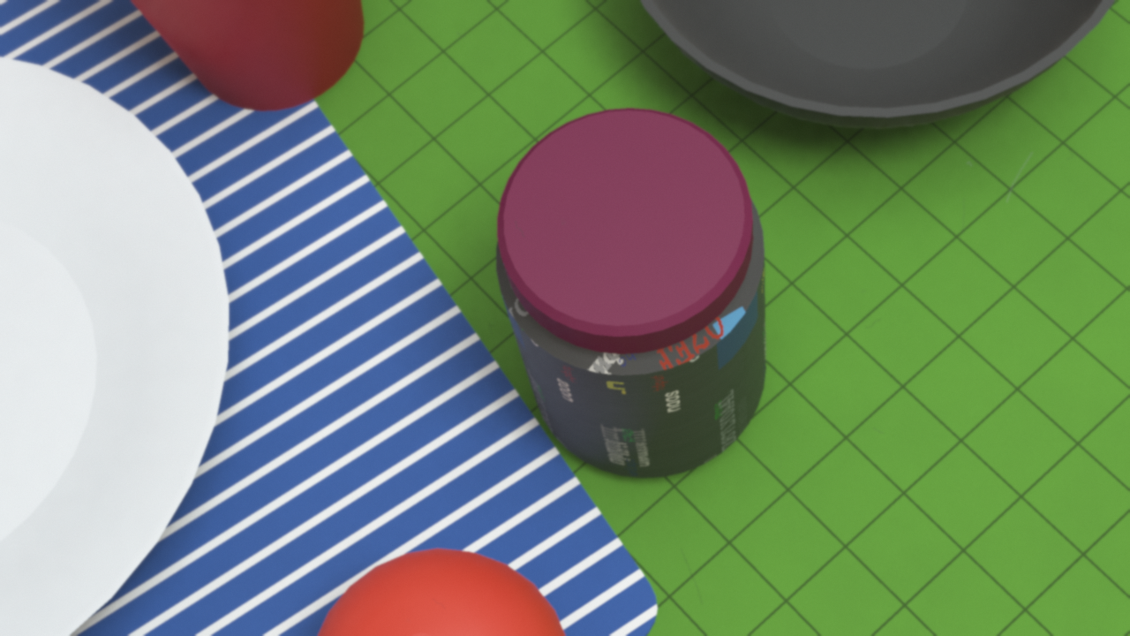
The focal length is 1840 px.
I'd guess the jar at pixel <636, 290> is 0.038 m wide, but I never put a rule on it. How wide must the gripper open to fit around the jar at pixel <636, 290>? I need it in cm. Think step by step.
Depth ≈ 47.4 cm
Edge pixels: (502, 294), (765, 291)
Apparent size = √((765 - 502)² + (294 - 291)²) = 263 px
Physical size = depth × apparent size / focal length = 47.4 × 263 / 1840 = 6.8 cm
